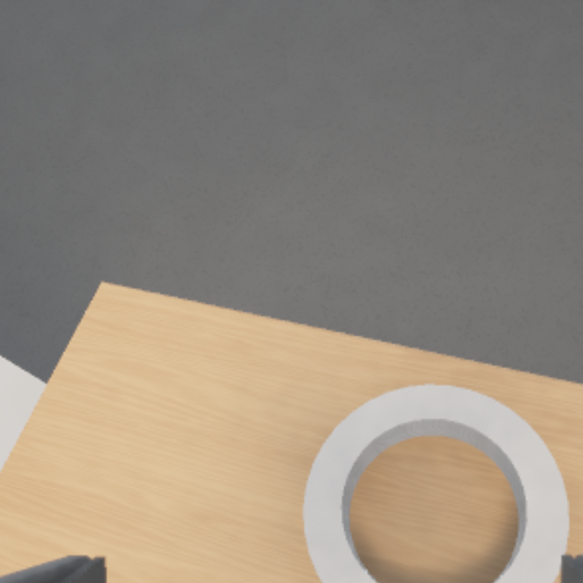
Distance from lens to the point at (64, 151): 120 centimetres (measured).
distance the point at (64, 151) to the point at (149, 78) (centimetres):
22.9
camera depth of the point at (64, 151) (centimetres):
120
